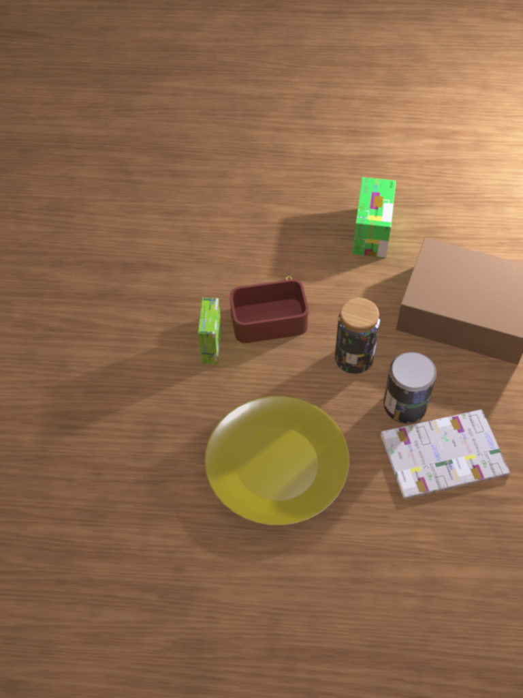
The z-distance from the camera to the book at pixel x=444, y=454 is 1.42 m.
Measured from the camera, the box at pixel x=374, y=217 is 1.61 m away.
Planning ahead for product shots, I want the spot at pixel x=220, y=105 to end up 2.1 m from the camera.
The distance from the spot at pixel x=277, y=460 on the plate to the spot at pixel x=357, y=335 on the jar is 0.24 m.
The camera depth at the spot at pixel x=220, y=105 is 1.92 m.
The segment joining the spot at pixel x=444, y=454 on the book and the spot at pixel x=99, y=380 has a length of 0.6 m.
